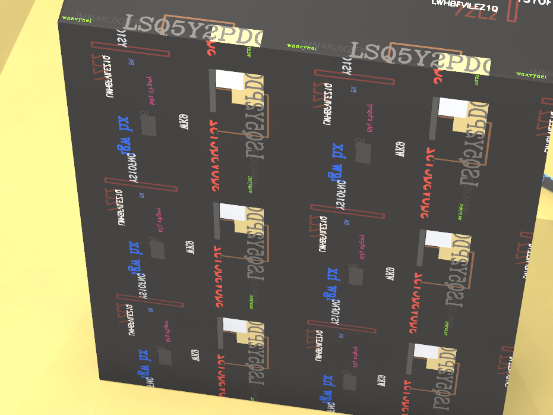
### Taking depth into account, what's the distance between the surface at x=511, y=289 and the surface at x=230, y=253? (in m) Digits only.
0.135

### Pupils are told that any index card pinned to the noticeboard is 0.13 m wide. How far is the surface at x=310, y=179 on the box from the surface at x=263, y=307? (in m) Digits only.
0.112

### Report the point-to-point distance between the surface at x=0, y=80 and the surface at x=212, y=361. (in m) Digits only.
0.254

